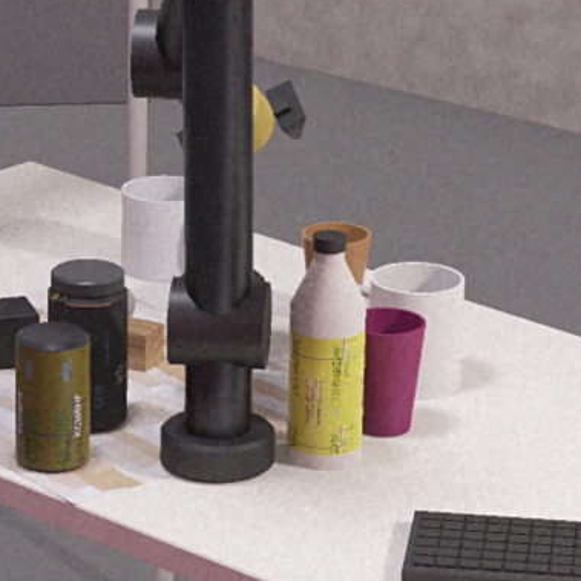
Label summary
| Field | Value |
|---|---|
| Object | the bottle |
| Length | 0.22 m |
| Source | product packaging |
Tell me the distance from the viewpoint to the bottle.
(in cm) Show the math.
Actual size ≈ 22.0 cm (given)
Endpoints: (323, 470), (329, 231)
Size in the image = √((329 − 323)² + (470 − 231)²) = 239 px
Focal length ≈ 3820 px
Distance from the camera = focal length × actual size ÷ size in the image = 3820 × 22.0 ÷ 239 = 351.6 cm
